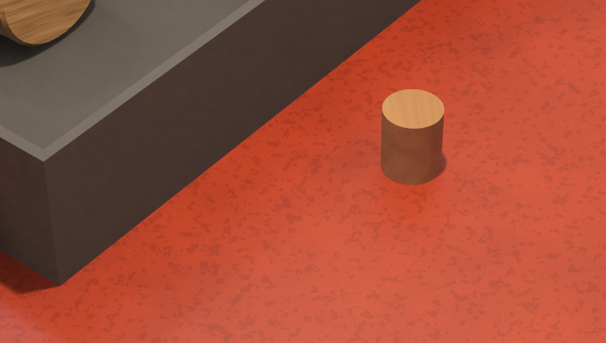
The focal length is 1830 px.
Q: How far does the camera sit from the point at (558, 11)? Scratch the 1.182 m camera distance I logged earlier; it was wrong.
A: 0.985 m
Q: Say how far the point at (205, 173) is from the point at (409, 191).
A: 0.099 m
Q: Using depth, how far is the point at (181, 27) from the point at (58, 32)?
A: 0.065 m
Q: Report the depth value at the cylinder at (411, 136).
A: 0.86 m
